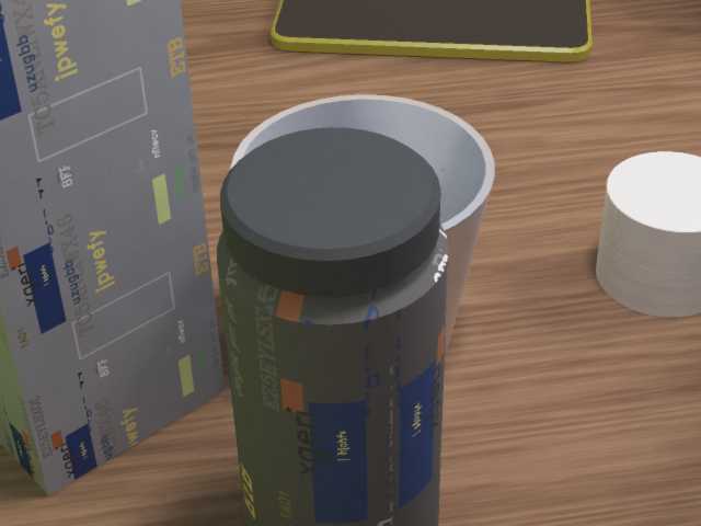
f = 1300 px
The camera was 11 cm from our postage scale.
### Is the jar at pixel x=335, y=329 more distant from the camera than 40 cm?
Nope.

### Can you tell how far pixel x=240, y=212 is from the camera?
Approximately 31.8 cm.

